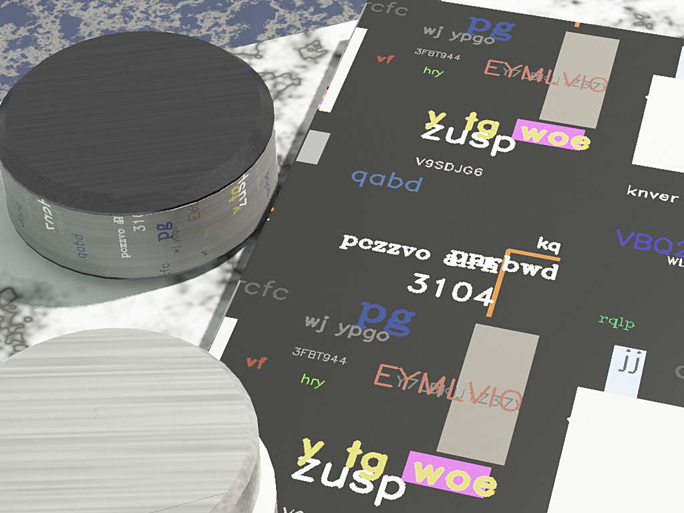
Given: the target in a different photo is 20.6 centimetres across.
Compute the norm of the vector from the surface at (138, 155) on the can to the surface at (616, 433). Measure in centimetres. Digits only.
16.1
